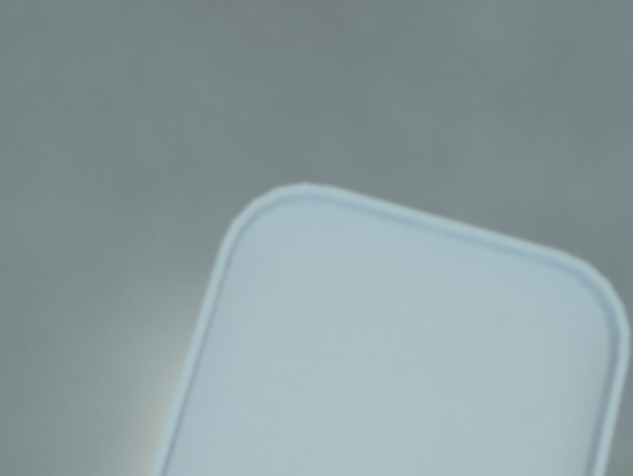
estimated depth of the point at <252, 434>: 0.274 meters
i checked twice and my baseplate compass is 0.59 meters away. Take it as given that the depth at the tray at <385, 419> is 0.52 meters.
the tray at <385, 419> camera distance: 0.52 meters
